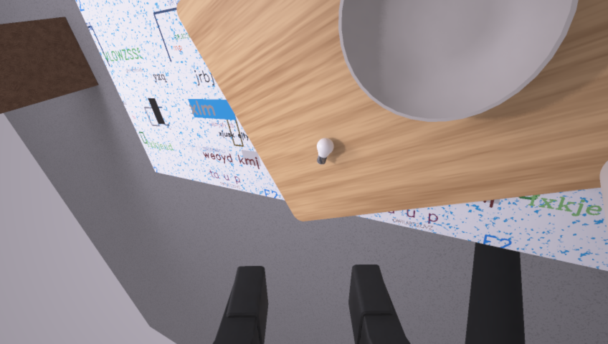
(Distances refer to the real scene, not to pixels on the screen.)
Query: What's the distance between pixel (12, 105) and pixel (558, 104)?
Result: 231.7 cm
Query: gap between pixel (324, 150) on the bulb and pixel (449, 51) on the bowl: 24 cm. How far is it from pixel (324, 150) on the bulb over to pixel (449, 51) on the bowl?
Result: 24 cm
